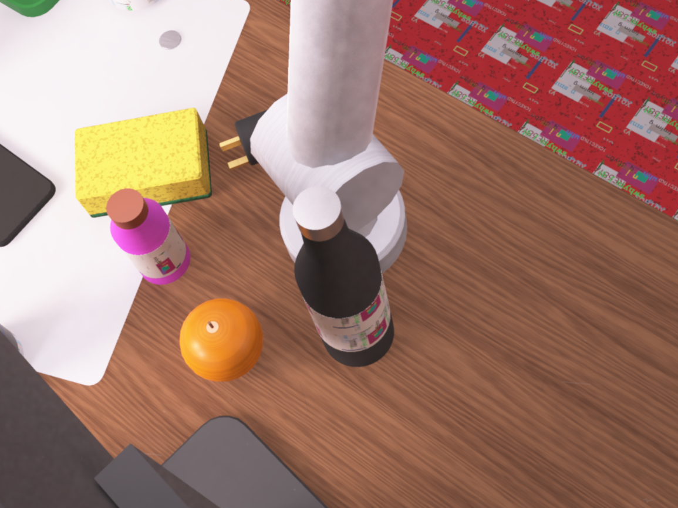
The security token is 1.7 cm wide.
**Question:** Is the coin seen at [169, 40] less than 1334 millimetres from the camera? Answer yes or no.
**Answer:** Yes

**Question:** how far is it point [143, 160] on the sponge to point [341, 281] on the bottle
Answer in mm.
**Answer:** 285 millimetres

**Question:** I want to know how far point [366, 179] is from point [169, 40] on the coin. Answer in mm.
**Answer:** 352 millimetres

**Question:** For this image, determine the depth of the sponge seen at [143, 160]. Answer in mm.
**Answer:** 862 millimetres

